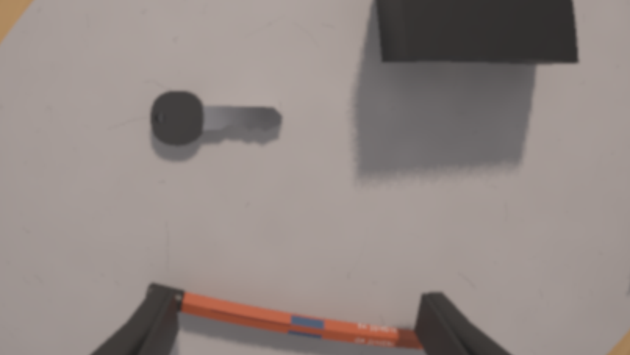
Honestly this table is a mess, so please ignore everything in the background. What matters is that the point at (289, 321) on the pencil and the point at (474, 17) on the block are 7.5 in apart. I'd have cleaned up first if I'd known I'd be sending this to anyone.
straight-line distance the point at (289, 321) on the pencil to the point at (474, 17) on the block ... 7.5 in
